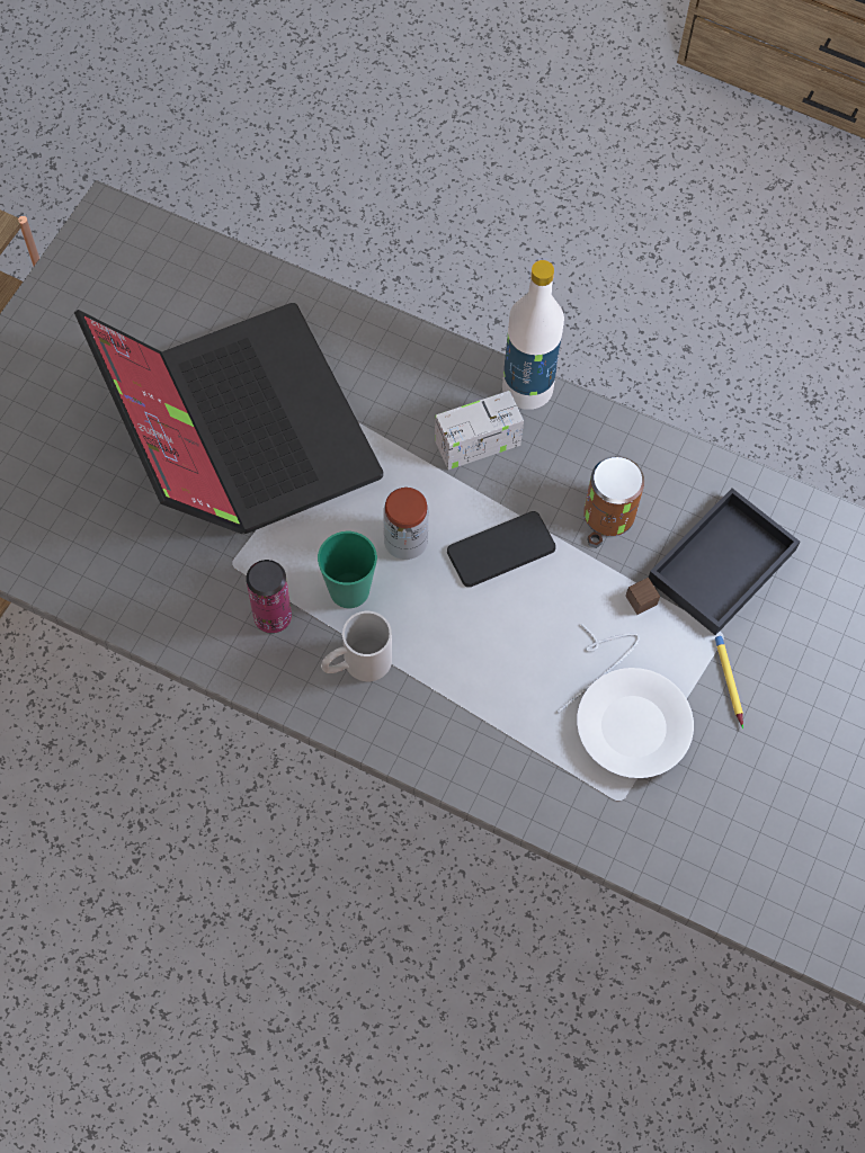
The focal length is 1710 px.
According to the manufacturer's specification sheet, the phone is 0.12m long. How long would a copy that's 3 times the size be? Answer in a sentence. It works out to 0.36m.
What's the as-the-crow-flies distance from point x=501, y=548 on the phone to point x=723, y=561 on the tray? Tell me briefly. Straight line: 0.26m.
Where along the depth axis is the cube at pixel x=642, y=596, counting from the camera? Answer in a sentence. The depth is 1.98m.
